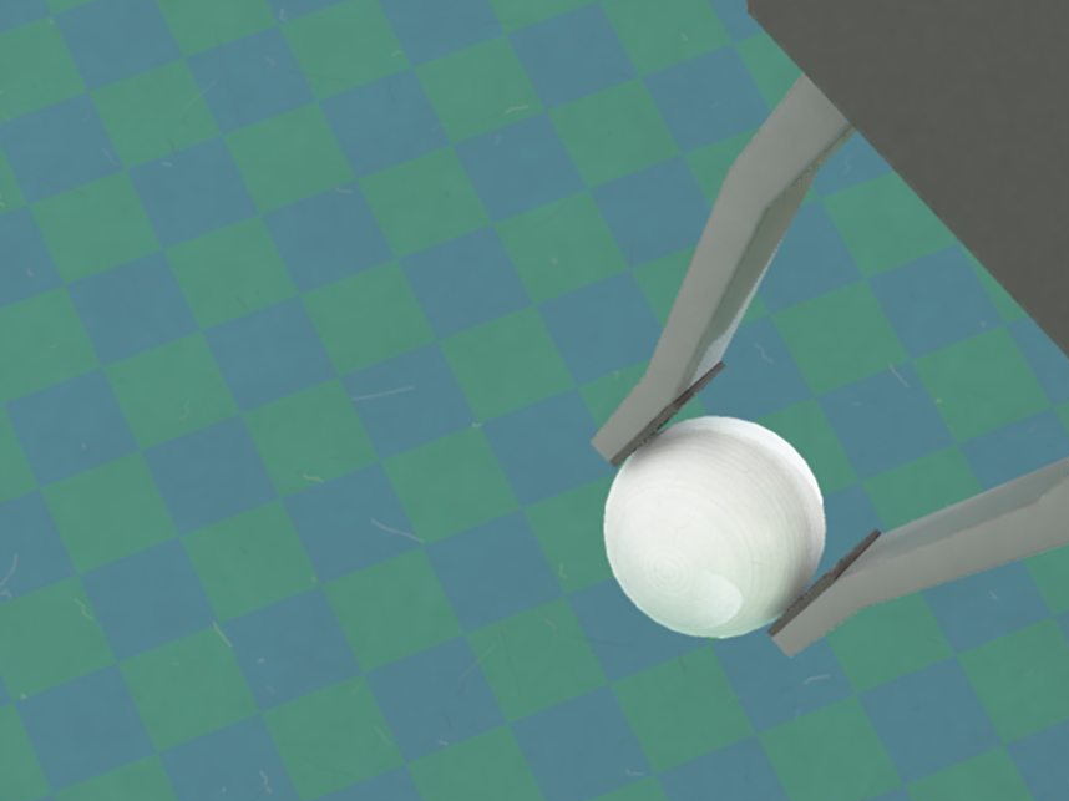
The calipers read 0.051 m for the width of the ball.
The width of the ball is 0.051 m.
